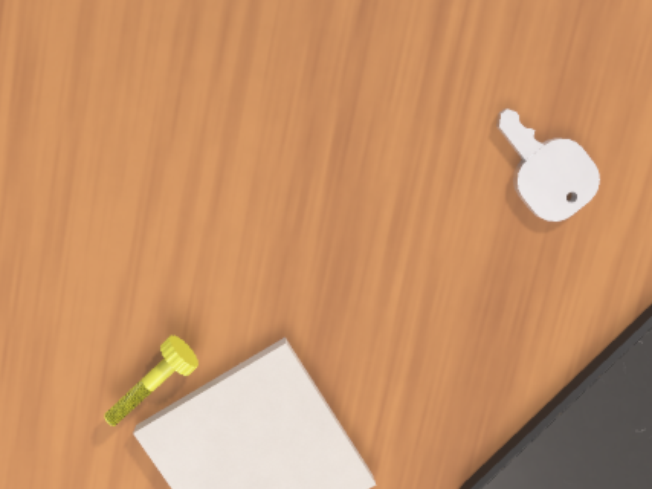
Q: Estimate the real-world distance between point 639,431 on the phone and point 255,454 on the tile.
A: I get 13.9 cm.
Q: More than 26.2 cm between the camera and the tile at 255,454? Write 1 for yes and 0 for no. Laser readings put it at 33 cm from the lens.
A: 1
